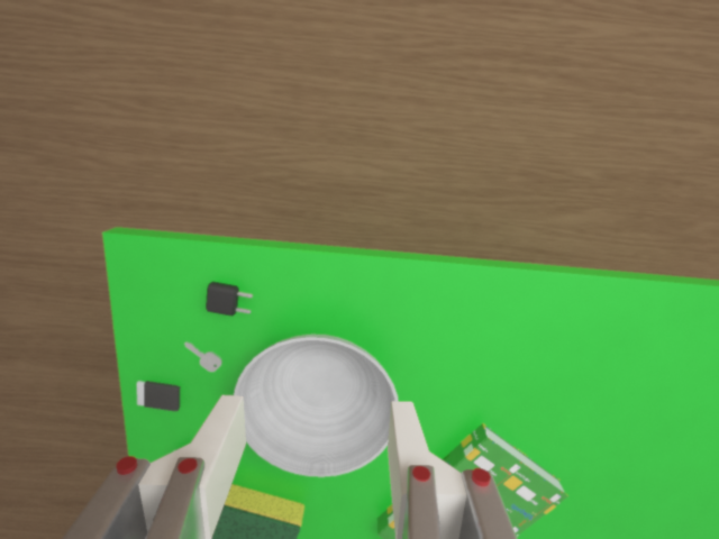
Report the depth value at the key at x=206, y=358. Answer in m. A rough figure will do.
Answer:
0.47m
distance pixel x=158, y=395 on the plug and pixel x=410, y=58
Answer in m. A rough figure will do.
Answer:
0.93m
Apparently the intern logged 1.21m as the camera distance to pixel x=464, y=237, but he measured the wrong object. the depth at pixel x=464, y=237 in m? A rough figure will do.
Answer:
1.15m
